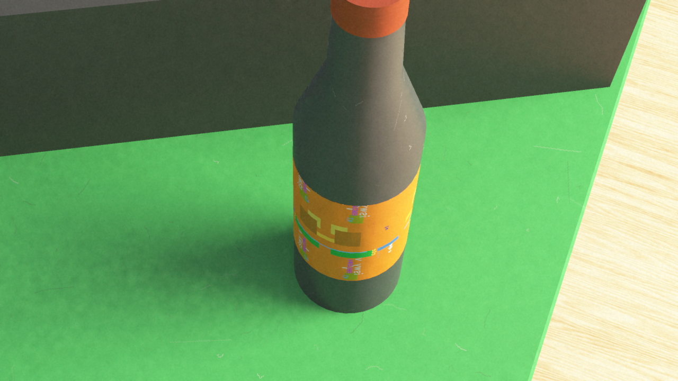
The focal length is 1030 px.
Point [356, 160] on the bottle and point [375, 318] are 0.149m apart.
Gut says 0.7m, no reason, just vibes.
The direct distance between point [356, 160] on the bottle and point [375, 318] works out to 0.149m.
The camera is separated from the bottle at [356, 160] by 0.439m.
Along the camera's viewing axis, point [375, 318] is 0.562m out.
